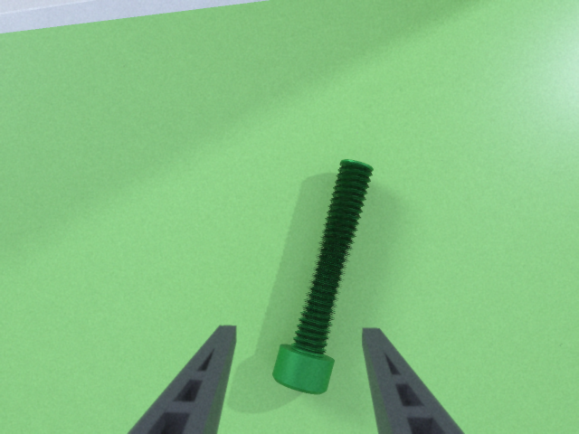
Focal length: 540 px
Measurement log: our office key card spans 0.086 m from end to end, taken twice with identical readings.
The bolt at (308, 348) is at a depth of 0.23 m.
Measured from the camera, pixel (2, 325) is 0.235 m away.
